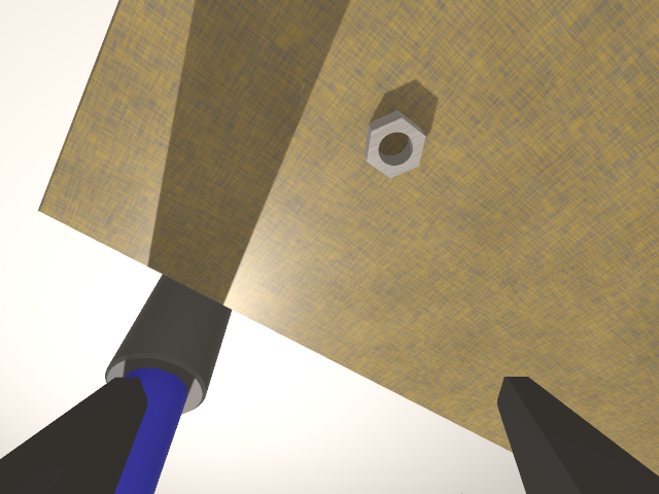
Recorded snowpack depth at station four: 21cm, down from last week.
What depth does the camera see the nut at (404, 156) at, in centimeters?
23.9cm

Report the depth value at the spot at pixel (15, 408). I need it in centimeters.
176.9cm

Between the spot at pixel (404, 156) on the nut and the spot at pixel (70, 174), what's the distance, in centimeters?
21.9cm

